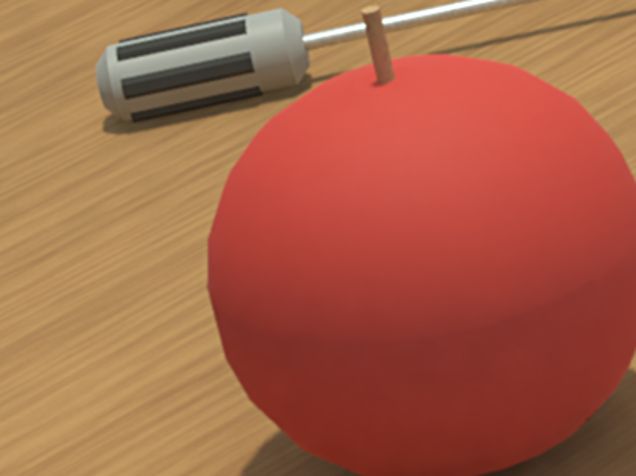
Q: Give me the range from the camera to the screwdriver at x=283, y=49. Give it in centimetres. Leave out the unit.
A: 54.5
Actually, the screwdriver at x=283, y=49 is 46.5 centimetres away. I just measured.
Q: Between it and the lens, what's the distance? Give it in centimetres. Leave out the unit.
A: 46.5
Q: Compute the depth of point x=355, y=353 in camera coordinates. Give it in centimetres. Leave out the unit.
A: 31.2
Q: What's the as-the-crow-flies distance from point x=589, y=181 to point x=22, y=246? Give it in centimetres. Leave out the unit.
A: 14
